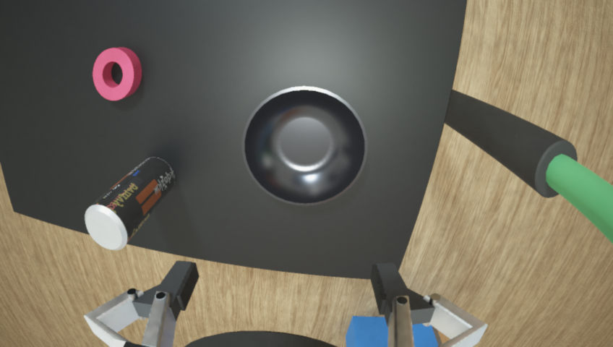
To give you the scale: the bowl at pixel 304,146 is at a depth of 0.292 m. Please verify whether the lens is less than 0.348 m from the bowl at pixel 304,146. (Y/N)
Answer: Y.
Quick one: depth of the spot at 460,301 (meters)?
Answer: 1.237 m.
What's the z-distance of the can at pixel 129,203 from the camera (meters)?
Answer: 0.226 m.
